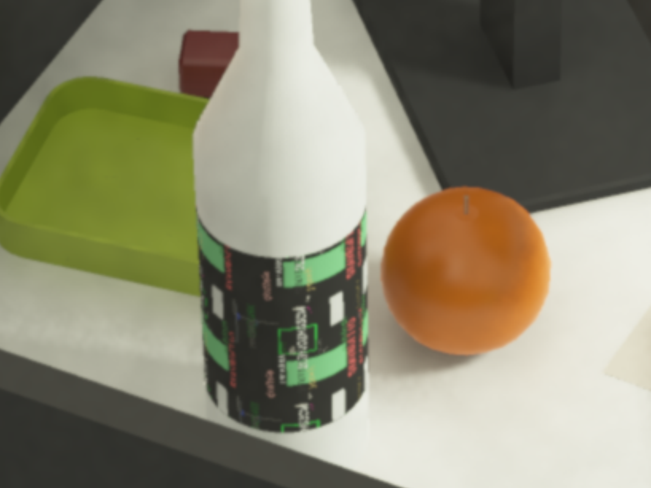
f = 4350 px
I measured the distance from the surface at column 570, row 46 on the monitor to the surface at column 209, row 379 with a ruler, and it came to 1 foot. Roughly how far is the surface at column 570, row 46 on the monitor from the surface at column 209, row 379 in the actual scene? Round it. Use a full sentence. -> The segment joining the surface at column 570, row 46 on the monitor and the surface at column 209, row 379 has a length of 1 foot.
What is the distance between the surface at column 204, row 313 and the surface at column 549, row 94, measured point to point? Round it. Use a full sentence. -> Going straight from the surface at column 204, row 313 to the surface at column 549, row 94 covers 1 foot.
